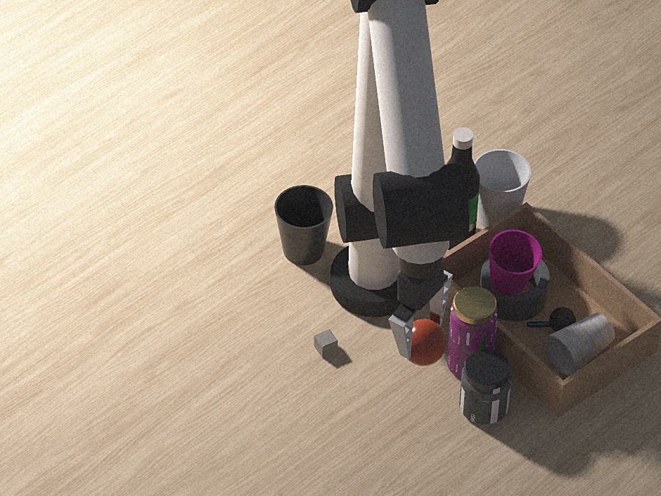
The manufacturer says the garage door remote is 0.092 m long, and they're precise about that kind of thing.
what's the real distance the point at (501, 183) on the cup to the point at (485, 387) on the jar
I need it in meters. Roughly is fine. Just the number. 0.4
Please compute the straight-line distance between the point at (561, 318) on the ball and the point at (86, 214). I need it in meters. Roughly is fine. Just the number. 0.8
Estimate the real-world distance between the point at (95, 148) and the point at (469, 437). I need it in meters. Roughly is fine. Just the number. 0.8
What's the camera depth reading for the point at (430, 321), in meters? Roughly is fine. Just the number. 3.7
